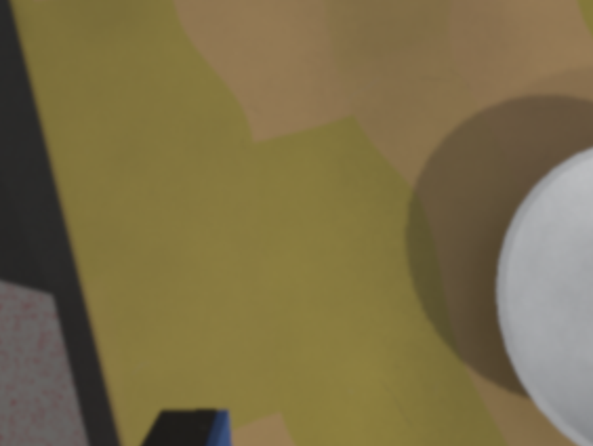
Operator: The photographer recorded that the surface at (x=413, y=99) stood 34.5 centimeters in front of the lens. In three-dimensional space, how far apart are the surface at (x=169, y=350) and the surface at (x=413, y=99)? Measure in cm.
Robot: From the surface at (x=169, y=350) to the surface at (x=413, y=99) it is 17.2 centimeters.
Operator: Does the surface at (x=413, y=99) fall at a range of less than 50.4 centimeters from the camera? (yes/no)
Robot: Yes.
